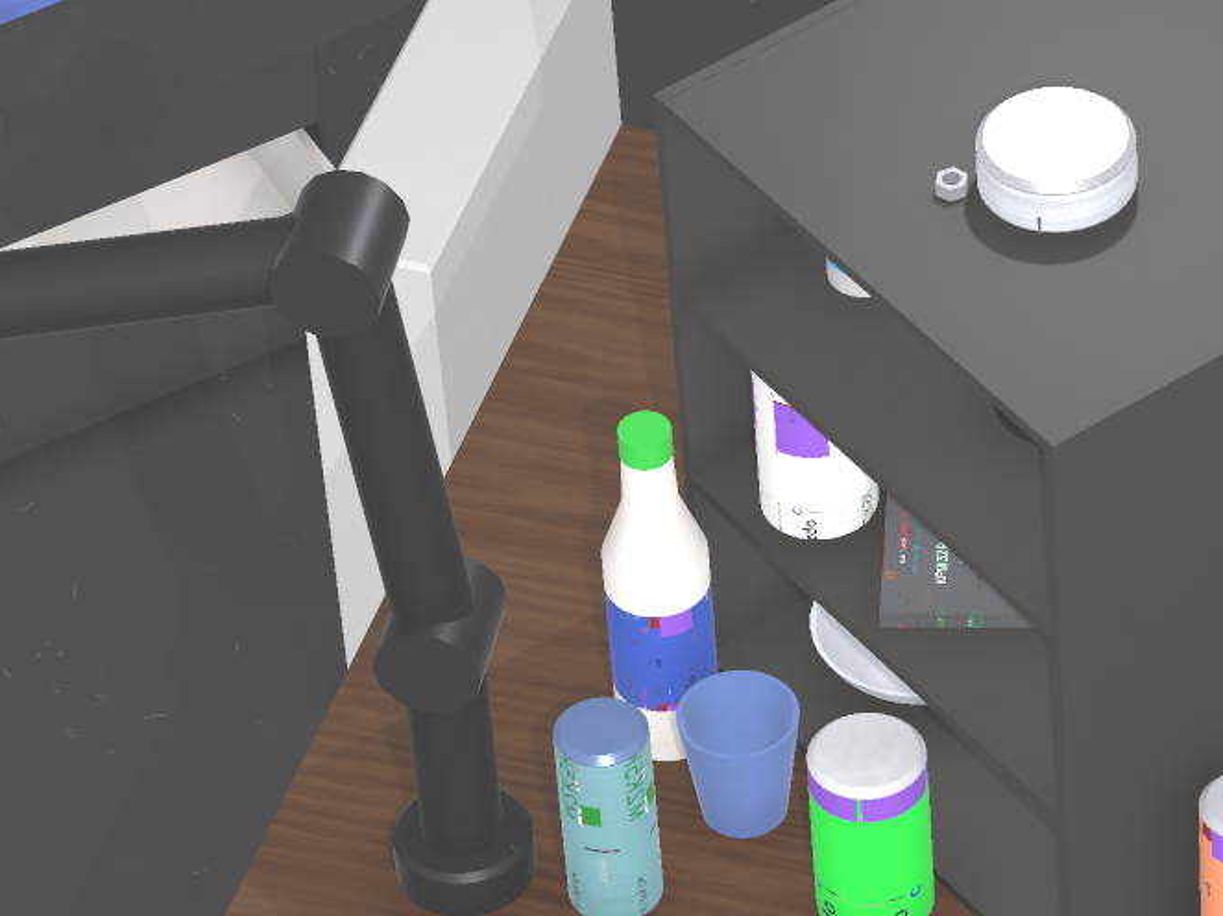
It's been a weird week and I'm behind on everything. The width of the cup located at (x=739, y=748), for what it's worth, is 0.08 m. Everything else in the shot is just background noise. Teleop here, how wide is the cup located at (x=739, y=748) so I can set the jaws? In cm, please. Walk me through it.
True span = 8.0 cm (your figure)
There's nothing to calculate: the width is 8.0 cm.
